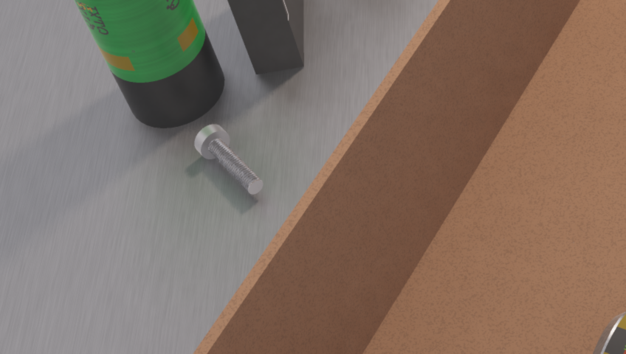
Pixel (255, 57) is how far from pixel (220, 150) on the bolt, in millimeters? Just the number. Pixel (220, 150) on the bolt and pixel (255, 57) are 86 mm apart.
86
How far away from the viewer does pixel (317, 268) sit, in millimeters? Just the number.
624
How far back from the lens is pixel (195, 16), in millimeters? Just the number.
825
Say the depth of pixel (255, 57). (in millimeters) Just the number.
861
